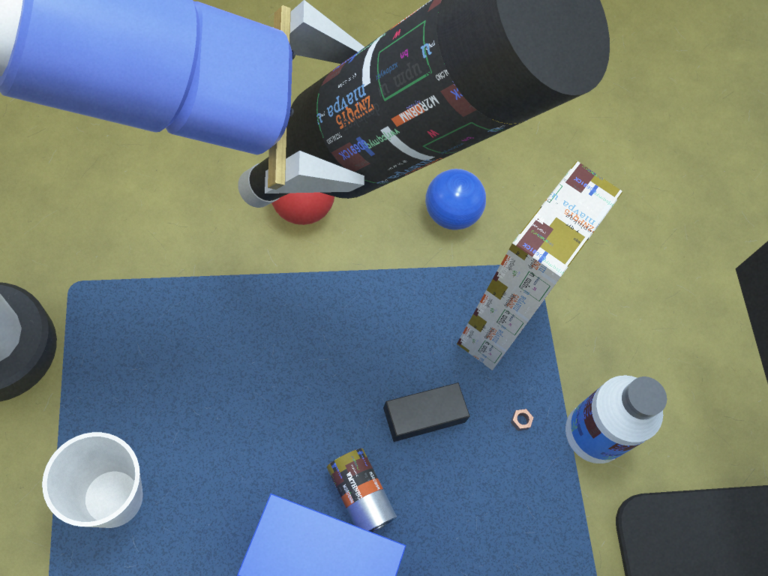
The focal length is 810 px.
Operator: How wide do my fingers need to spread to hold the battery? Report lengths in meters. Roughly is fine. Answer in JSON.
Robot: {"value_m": 0.03}
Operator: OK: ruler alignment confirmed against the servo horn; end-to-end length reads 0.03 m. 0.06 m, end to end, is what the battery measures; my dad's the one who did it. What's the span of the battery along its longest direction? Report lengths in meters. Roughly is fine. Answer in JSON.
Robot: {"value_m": 0.06}
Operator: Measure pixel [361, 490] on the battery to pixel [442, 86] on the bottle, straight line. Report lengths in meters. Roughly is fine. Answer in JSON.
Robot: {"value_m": 0.34}
